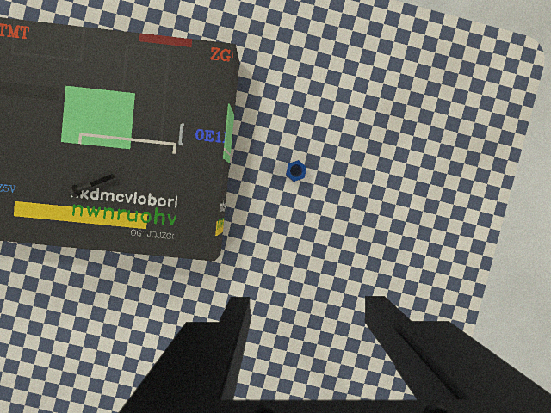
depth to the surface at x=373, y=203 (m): 0.182
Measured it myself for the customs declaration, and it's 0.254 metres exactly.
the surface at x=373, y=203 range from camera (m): 0.254
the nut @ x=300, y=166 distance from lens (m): 0.243
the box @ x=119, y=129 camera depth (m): 0.218
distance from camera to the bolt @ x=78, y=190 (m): 0.212
